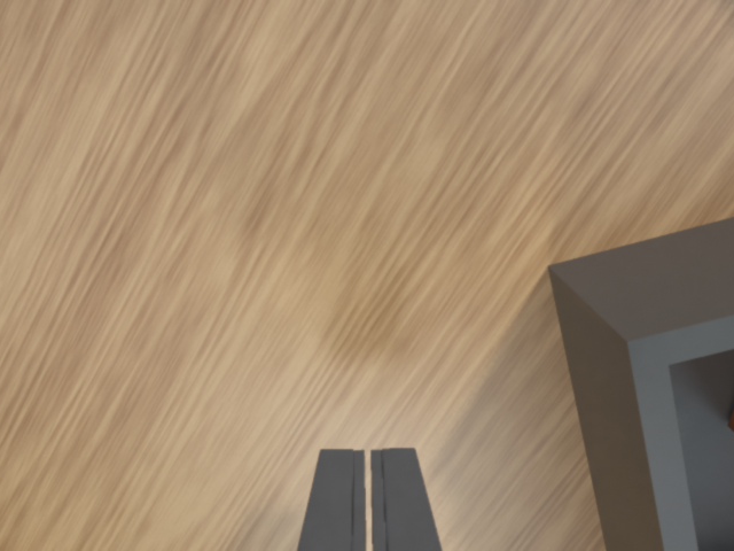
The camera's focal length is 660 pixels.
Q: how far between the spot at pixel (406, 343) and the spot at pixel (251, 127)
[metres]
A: 0.06 metres.
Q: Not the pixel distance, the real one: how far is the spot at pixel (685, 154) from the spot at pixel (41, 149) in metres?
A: 0.138 metres.
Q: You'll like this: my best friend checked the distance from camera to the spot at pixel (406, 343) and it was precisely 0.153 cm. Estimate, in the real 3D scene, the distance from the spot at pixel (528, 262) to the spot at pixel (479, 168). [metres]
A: 0.024 metres.
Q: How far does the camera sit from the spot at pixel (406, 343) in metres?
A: I think there's been a mix-up: it looks like 0.153 metres, not 0.153 cm.
